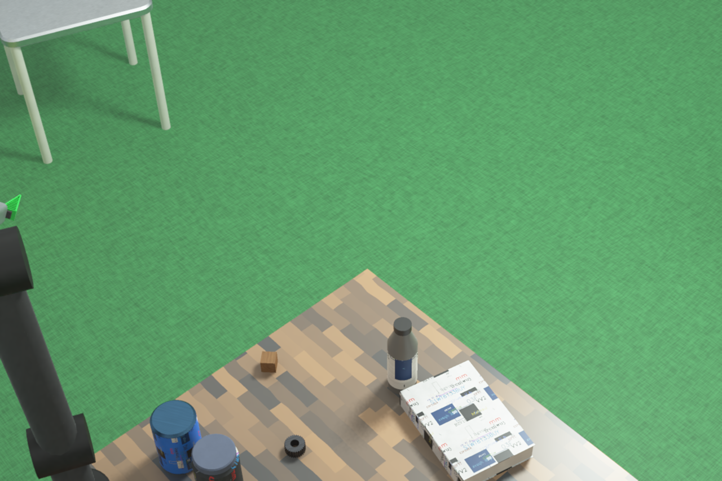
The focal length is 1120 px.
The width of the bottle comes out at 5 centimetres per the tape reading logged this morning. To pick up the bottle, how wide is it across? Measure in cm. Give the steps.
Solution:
True size = 5.0 cm (your figure)
Answer: 5.0 cm
